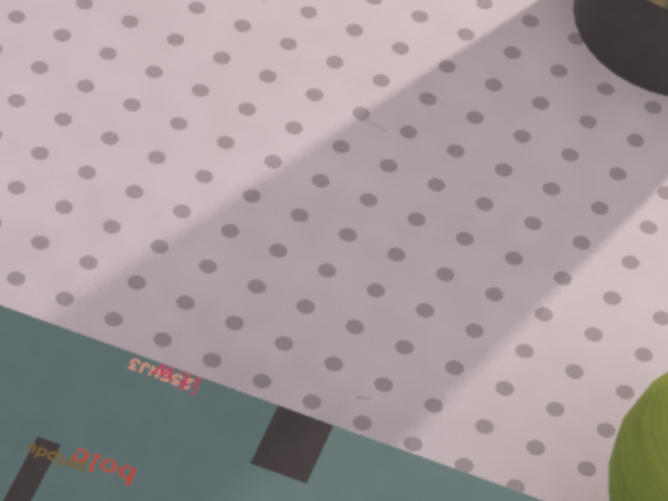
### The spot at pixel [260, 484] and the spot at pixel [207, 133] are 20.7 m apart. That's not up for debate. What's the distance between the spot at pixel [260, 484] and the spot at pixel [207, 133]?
That 20.7 m doesn't fit this picture. I'd estimate 20.7 centimeters.

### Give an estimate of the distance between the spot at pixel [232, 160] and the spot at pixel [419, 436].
12.5 centimeters

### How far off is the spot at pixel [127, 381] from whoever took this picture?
105.3 centimeters

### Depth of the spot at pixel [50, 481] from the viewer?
102.6 centimeters

